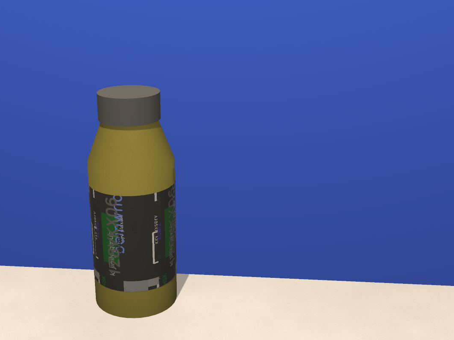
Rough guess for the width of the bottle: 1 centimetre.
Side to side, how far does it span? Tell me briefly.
Roughly 4.1 centimetres.
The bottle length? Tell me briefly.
11.5 centimetres.
